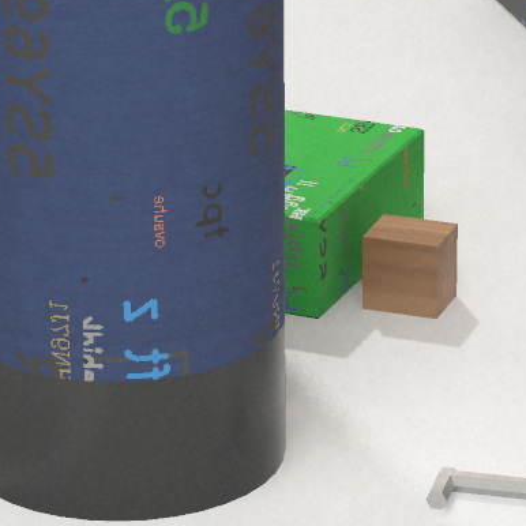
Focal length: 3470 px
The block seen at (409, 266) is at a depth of 40.5 inches.
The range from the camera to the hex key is 36.1 inches.
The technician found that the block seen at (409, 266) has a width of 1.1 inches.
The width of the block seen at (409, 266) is 1.1 inches.
